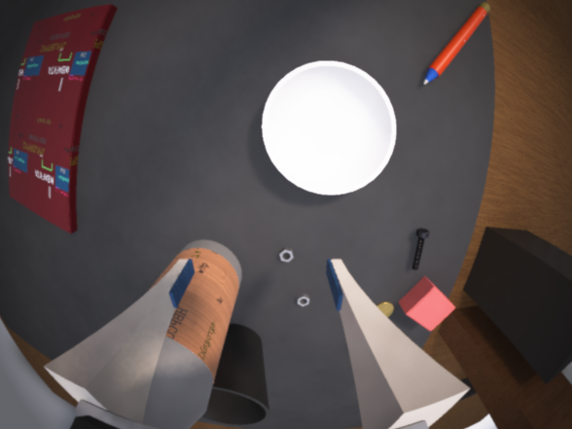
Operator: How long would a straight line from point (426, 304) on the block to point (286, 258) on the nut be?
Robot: I'd say 13.6 cm.
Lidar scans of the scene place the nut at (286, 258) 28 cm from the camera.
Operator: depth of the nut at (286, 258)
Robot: It's 28 cm.
